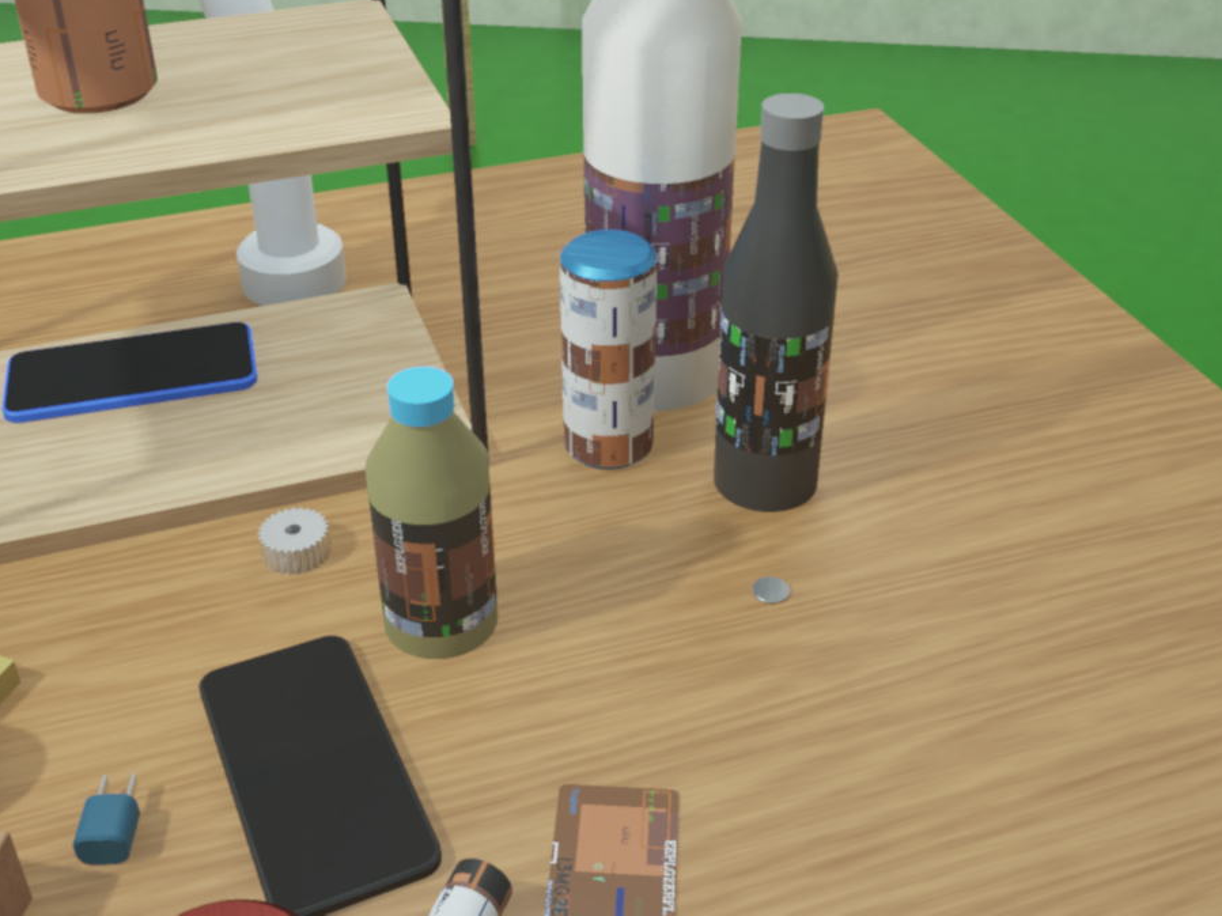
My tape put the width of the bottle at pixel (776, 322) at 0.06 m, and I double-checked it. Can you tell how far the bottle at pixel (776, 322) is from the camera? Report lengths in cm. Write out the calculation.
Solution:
True size = 6.0 cm (your figure)
Endpoints: (721, 299), (835, 306)
Size in the image = sqrt((835 - 721)^2 + (306 - 299)^2) = 114 px
Focal length ≈ 1470 px
Depth = focal length * true size / size in the image = 1470 * 6.0 / 114 = 77.4 cm
